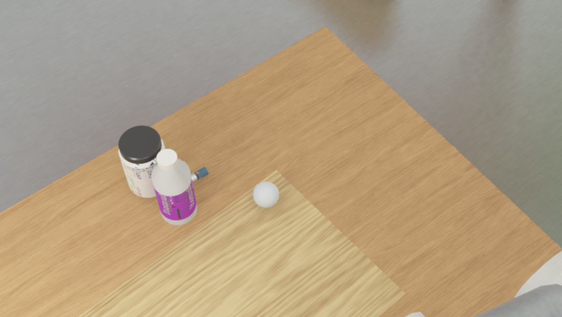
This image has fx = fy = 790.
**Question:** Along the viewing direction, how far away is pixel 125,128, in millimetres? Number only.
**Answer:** 2408

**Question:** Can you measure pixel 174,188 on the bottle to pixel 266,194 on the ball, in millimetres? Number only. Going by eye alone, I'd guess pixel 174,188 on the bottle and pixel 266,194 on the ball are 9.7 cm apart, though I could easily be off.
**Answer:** 154

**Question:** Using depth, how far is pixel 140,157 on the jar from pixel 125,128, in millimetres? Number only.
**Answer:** 1230

